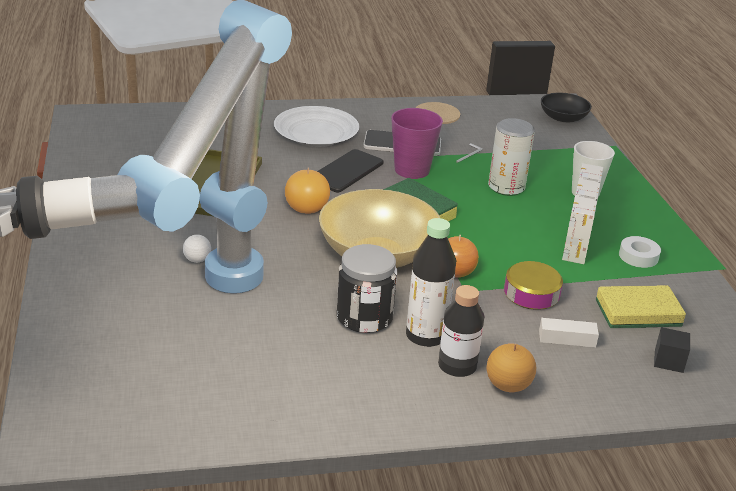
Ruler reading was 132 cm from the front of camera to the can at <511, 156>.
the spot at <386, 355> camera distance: 106 cm
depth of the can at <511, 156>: 132 cm
